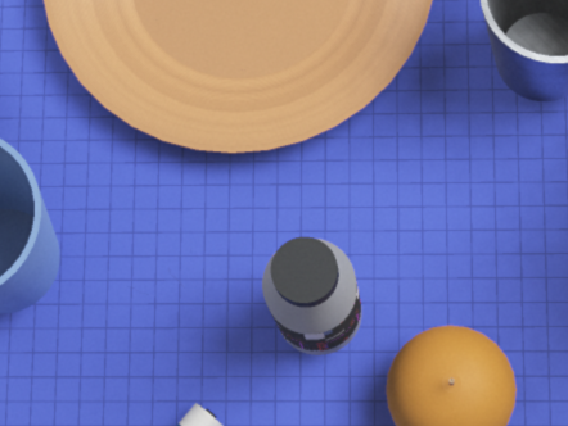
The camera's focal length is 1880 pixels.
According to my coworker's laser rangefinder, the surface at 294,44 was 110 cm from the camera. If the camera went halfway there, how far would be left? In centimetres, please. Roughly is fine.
55 cm
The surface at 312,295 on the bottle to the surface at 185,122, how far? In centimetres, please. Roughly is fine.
approximately 18 cm
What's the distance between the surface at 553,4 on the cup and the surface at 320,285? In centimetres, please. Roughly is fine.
approximately 25 cm
